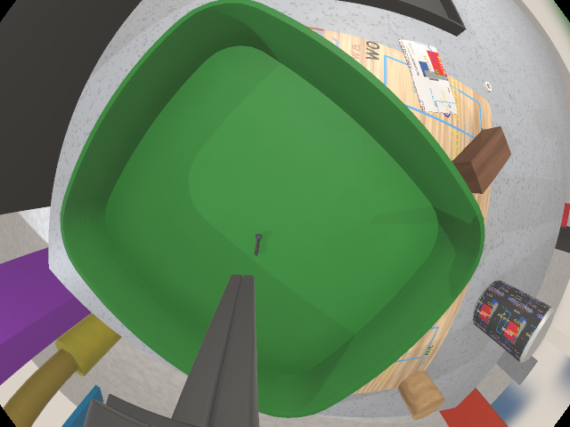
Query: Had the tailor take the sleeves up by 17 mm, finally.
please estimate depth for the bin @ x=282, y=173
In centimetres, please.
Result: 16.3
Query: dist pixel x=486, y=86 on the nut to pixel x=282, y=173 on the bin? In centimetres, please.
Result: 28.3
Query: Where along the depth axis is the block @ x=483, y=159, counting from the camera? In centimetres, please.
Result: 13.4
